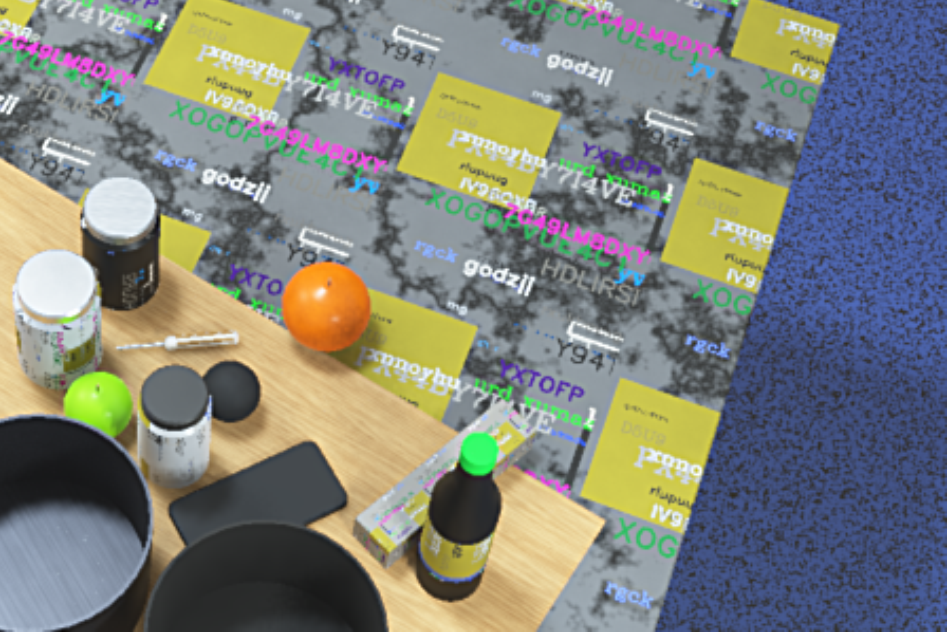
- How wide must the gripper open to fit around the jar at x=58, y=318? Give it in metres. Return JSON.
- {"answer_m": 0.07}
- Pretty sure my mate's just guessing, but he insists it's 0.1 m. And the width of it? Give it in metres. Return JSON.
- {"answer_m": 0.07}
